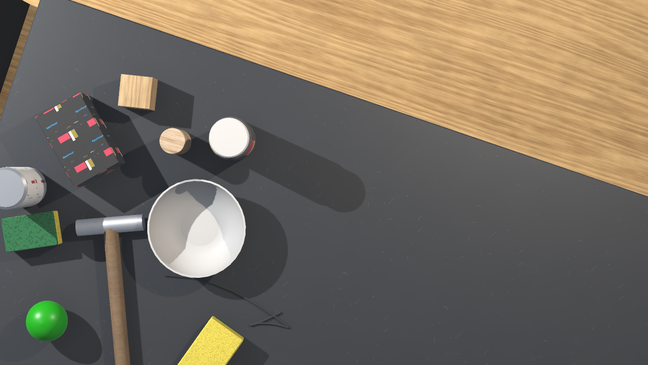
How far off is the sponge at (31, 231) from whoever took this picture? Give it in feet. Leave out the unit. 5.7
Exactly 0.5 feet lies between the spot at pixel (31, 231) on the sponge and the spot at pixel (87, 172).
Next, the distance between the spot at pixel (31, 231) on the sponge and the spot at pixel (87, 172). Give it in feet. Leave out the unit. 0.5
